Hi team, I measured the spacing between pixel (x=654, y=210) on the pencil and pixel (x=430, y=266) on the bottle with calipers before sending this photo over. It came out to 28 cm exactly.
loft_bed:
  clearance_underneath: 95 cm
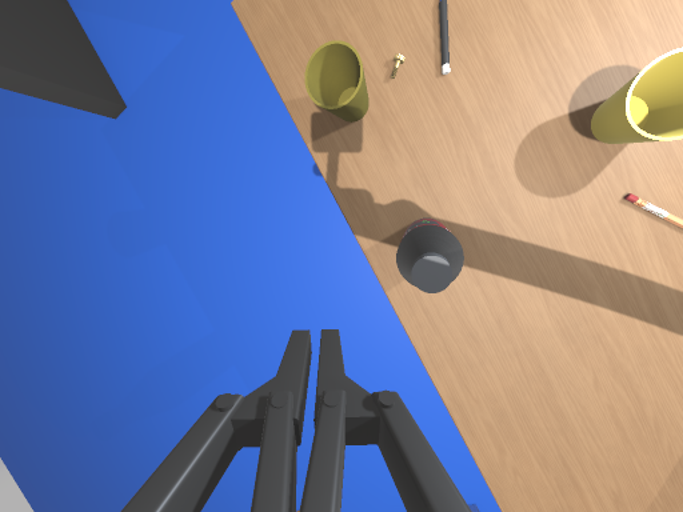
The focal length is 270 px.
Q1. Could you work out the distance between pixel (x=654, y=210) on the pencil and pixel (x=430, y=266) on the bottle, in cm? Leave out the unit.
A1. 28

